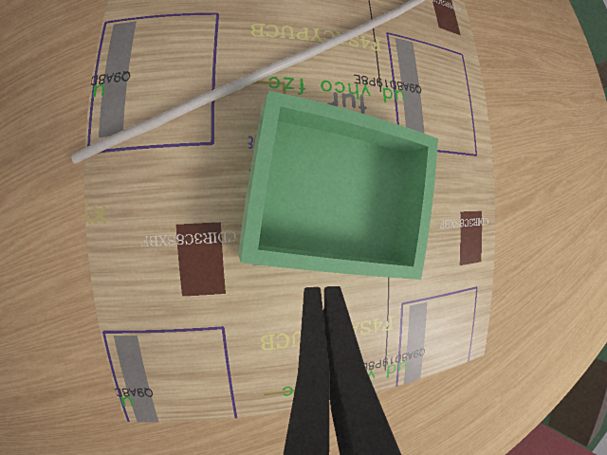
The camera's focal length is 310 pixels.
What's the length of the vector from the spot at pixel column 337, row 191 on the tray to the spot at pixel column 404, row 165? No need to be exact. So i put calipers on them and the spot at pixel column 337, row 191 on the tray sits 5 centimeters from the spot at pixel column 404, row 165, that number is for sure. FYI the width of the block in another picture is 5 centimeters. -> 5 centimeters
